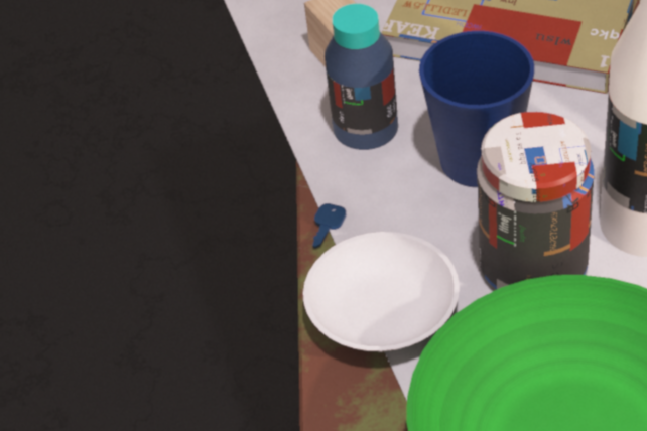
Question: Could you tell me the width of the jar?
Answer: 6.7 centimeters

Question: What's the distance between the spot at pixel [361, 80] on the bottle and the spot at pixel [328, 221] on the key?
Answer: 9.4 centimeters

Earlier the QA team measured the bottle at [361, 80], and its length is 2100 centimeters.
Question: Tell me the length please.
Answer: 2100 centimeters can't be right. It looks like about 10.2 centimeters.

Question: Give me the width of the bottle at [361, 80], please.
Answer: 4.5 centimeters

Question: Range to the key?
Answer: 97.9 centimeters

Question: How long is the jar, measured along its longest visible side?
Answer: 9.9 centimeters

